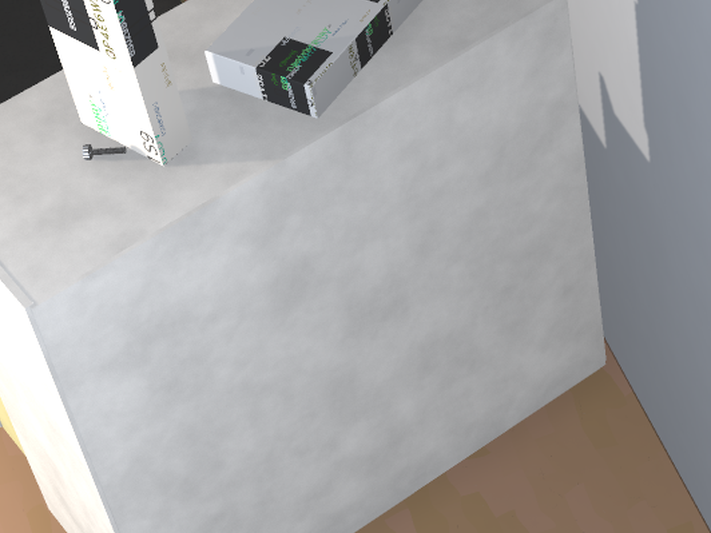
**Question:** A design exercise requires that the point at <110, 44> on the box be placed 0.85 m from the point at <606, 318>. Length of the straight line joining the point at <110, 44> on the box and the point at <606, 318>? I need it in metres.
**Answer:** 1.14 m.

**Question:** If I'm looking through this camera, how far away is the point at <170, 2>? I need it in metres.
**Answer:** 3.68 m.

